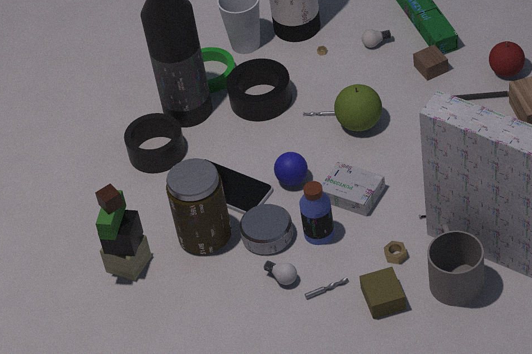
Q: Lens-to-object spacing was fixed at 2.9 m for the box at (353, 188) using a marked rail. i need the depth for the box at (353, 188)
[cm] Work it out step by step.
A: Depth = 290.0 cm (your figure)
So the depth is 290.0 cm.
